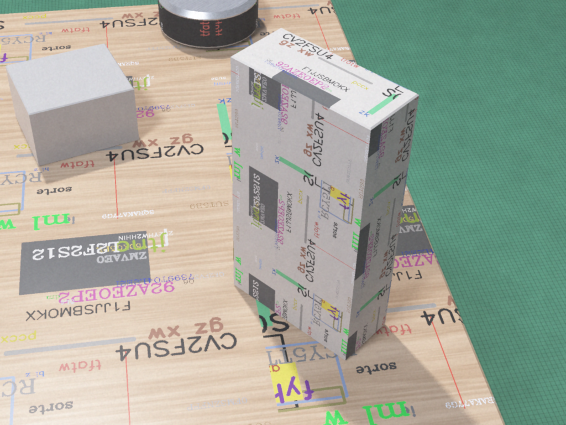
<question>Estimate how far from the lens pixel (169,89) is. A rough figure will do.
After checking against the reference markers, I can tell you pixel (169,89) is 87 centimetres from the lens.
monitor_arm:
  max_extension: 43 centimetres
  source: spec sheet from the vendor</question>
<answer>87 centimetres, going by the figure you gave.</answer>
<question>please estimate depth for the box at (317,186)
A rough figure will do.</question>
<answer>That's 56 centimetres.</answer>
